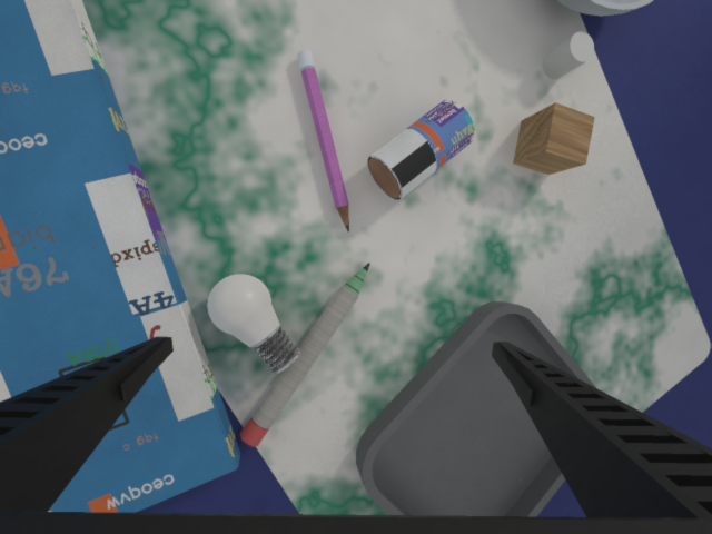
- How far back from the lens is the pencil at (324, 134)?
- 17.7 cm
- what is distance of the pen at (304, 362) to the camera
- 17.4 cm
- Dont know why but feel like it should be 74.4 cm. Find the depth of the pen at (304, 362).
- 17.4 cm
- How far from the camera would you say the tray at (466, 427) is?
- 20.6 cm
